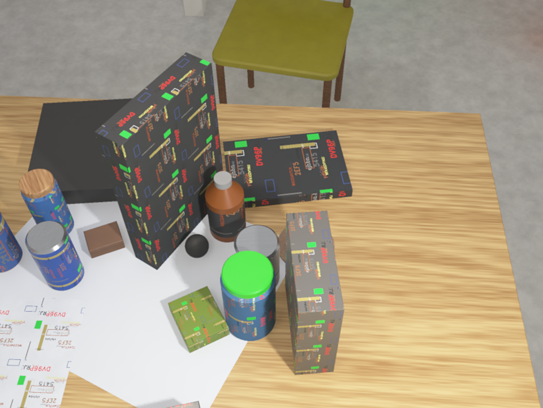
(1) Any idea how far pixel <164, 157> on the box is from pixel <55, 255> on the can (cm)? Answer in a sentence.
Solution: Taking depth into account, pixel <164, 157> on the box and pixel <55, 255> on the can are 23.9 cm apart.
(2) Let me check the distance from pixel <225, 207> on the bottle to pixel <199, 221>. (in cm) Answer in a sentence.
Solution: In the real scene, pixel <225, 207> on the bottle and pixel <199, 221> are separated by 12 cm, point to point.
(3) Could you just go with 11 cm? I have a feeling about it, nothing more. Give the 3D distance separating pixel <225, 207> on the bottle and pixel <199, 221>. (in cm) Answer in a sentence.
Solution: The Euclidean distance from pixel <225, 207> on the bottle to pixel <199, 221> measures 12 cm.
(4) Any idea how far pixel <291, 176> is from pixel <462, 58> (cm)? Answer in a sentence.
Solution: The 3D distance between pixel <291, 176> and pixel <462, 58> comes to 191.1 cm.
